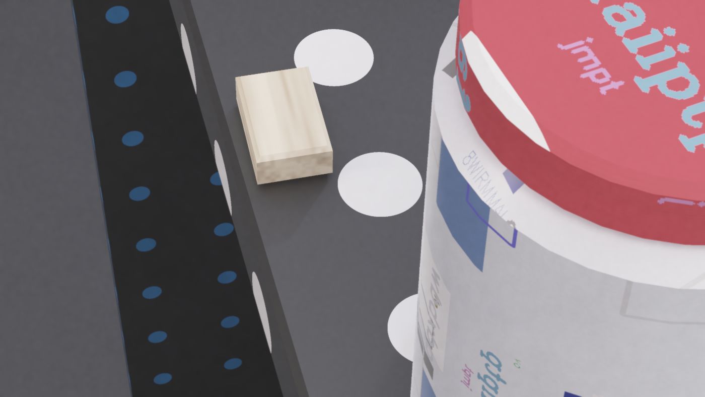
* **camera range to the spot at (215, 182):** 44.5 in
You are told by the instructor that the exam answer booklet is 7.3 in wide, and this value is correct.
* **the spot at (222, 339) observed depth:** 49.8 in
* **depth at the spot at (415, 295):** 16.7 in
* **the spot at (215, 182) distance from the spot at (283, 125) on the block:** 27.2 in
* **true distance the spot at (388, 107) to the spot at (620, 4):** 7.1 in
